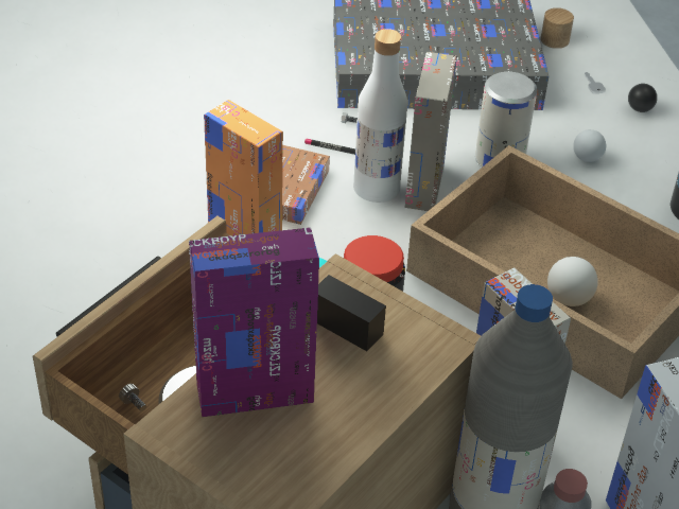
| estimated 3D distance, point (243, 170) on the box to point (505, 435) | 490 millimeters |
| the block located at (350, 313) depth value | 1182 millimeters |
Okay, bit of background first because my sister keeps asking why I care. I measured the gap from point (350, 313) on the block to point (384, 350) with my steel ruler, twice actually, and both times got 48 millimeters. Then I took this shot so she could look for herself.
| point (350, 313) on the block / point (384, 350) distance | 48 millimeters |
